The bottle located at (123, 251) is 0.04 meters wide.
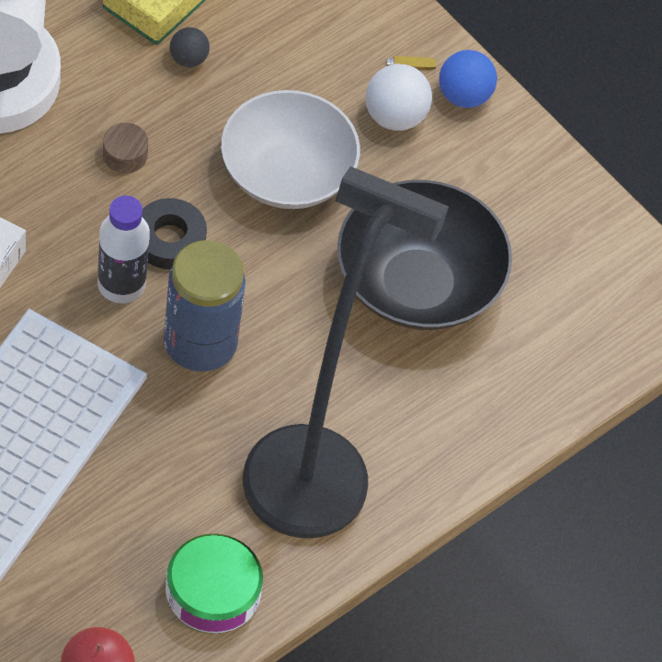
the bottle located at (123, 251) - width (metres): 0.04
